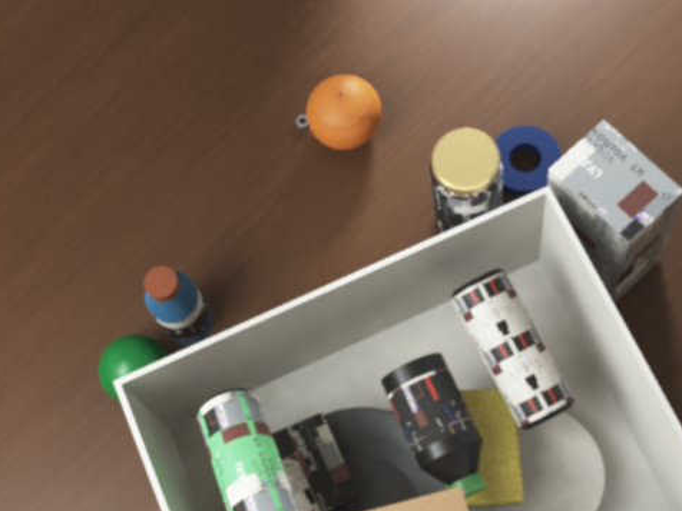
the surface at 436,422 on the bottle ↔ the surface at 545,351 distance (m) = 0.115
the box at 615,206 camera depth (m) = 1.05
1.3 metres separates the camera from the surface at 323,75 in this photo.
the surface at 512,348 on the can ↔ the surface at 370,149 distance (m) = 0.309
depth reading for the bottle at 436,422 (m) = 1.024
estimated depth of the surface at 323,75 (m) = 1.3
